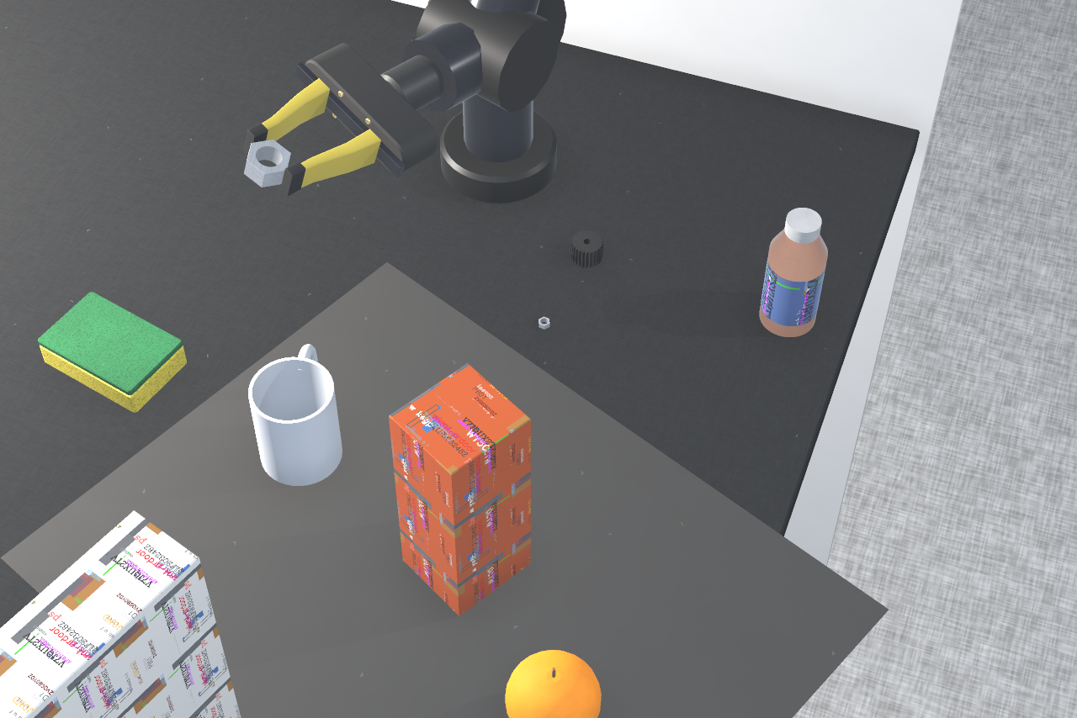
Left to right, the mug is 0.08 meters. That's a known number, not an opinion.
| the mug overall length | 0.13 meters |
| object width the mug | 0.08 meters |
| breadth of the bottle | 0.06 meters |
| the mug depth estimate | 1.74 meters |
